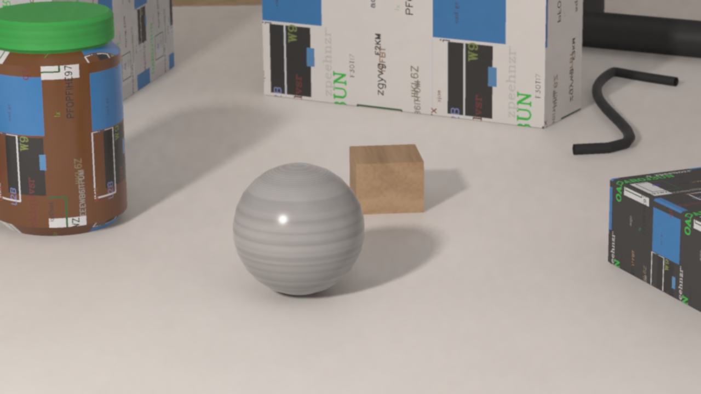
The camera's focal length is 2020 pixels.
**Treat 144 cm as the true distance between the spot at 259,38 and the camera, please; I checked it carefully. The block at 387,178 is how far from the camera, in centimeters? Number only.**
99.8

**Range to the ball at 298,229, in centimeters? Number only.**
85

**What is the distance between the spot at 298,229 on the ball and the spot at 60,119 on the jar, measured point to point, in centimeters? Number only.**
16.2

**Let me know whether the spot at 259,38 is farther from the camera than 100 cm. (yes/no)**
Yes.

